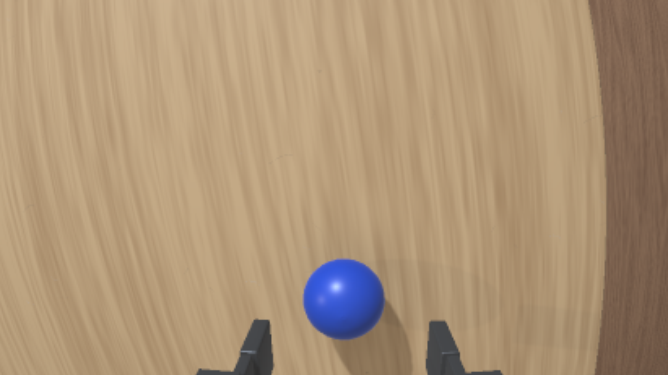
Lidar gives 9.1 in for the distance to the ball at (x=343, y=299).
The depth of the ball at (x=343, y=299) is 9.1 in.
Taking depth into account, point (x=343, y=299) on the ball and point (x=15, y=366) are 13.5 in apart.
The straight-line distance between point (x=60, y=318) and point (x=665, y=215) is 52.8 in.
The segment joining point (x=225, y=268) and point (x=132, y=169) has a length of 3.7 in.
